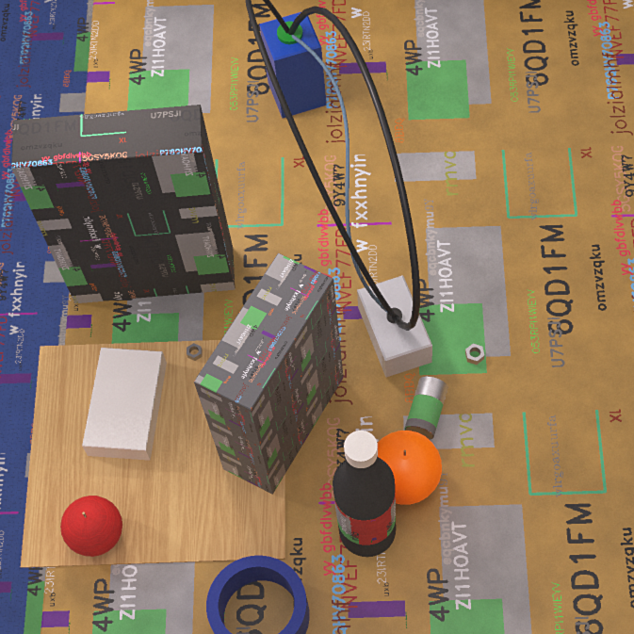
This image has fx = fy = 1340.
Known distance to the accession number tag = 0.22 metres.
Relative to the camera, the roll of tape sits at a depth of 1.37 metres.
